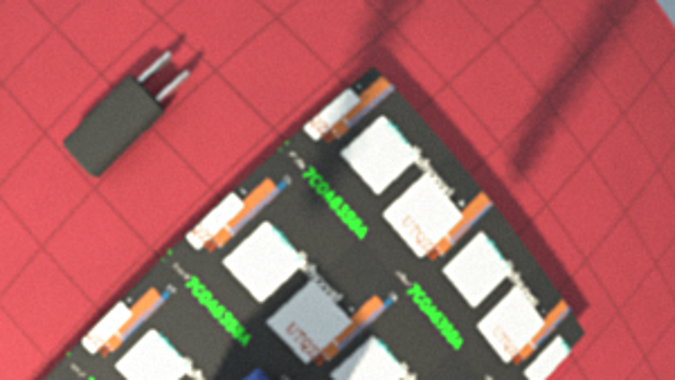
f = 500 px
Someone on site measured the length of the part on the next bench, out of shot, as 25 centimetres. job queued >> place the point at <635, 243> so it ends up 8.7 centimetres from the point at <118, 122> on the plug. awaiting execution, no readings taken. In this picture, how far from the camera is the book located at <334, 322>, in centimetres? 21.2
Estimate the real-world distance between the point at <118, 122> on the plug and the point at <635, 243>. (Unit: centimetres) 27.4
